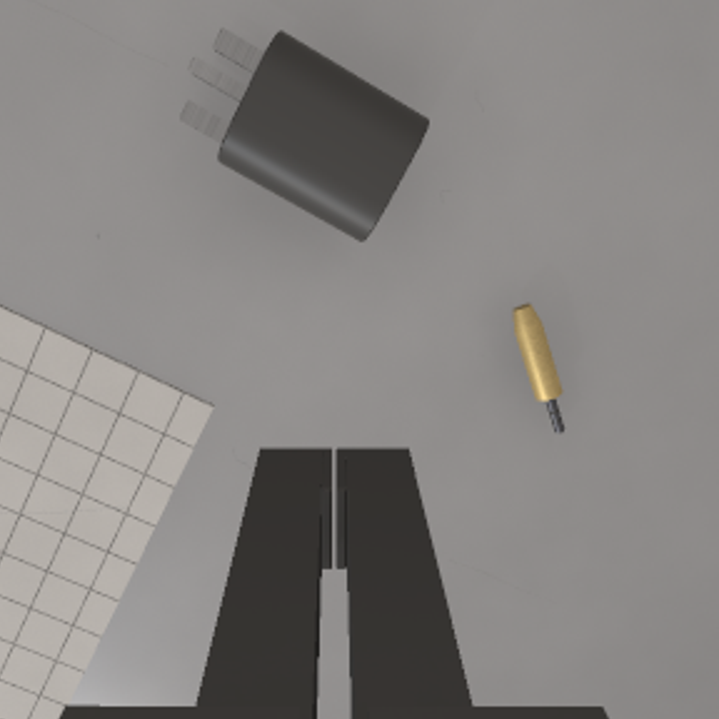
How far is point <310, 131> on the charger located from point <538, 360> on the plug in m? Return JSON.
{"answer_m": 0.107}

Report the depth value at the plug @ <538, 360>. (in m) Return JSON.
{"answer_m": 0.254}

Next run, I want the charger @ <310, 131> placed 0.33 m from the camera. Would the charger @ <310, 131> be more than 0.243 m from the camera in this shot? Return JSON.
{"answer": false}

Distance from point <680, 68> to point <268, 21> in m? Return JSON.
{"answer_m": 0.128}

